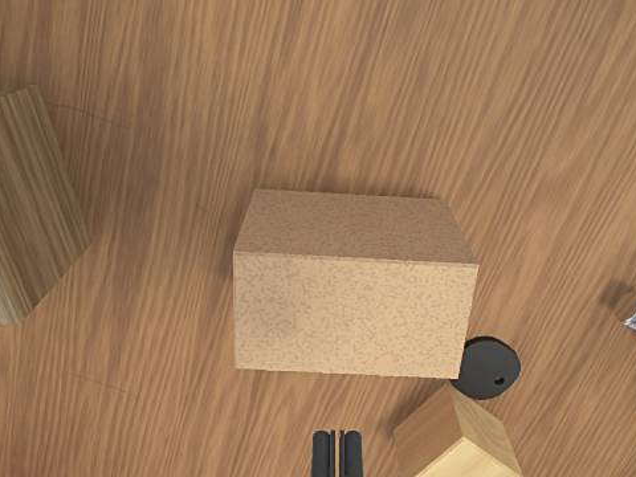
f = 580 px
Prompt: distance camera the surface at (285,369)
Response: 6.6 inches.

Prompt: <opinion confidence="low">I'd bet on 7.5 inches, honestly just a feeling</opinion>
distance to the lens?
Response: 6.6 inches.

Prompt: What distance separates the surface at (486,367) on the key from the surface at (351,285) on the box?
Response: 3.8 inches.

